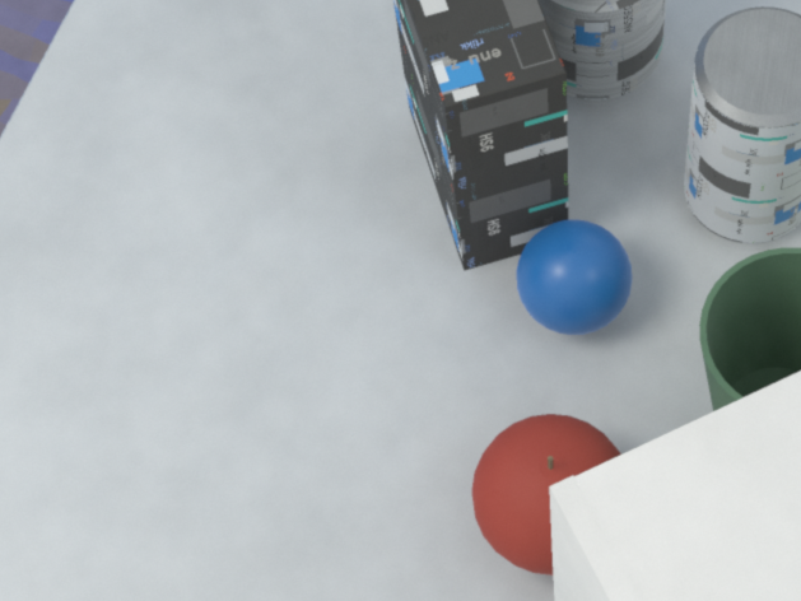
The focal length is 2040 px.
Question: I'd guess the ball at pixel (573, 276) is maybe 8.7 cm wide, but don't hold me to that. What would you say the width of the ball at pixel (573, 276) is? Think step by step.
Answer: Depth: about 98.4 cm
Endpoints: (517, 276), (630, 276)
Span in the image = 630 - 517 = 113 px
Real span = depth * span in the image / focal length = 98.4 * 113 / 2040 = 5.5 cm
